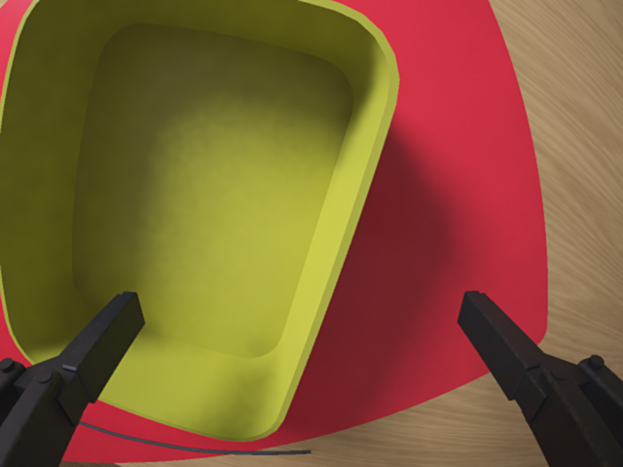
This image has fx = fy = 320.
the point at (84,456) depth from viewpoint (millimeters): 191
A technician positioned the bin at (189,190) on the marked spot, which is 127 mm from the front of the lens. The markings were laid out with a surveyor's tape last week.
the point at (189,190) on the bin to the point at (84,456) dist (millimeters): 275
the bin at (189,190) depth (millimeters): 127
